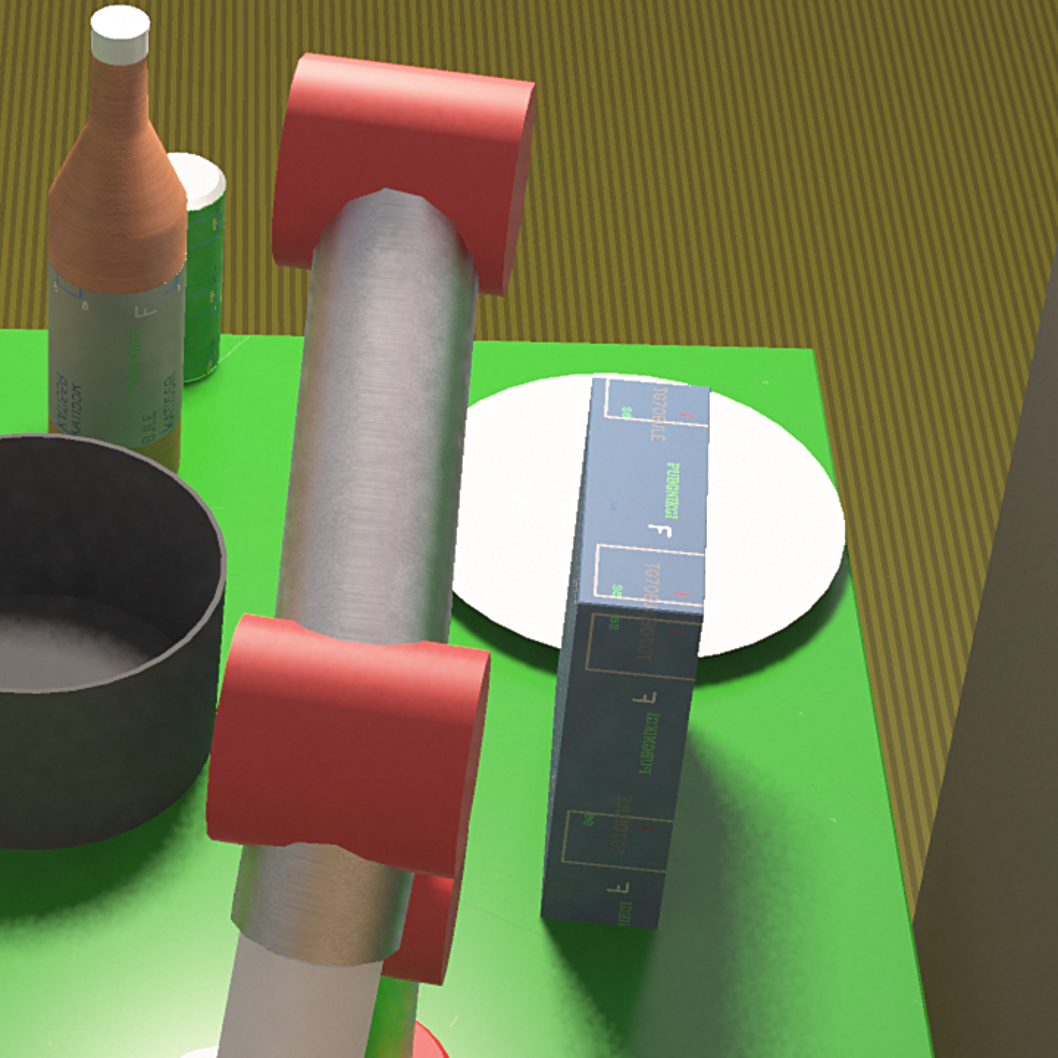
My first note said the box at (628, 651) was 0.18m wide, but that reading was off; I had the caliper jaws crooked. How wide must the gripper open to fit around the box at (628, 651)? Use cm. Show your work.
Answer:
Distance ≈ 187.0 cm
Opposite edges: (562, 644), (697, 660)
Span in the image = √((697 − 562)² + (660 − 644)²) = 136 px
Focal length ≈ 3940 px
Physical span = distance × span in the image / focal length = 187.0 × 136 / 3940 = 6.5 cm
